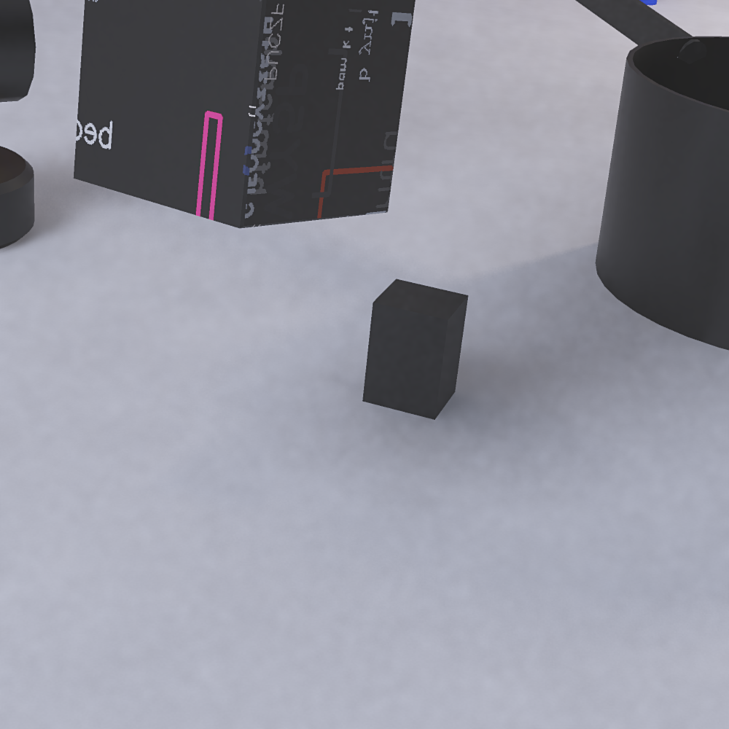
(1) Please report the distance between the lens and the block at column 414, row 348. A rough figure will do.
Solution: 57 cm
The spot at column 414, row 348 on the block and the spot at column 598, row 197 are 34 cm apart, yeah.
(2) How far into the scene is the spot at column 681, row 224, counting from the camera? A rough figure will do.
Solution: 67 cm
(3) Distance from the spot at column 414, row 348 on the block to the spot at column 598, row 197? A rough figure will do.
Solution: 34 cm
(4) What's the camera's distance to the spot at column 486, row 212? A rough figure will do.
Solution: 83 cm
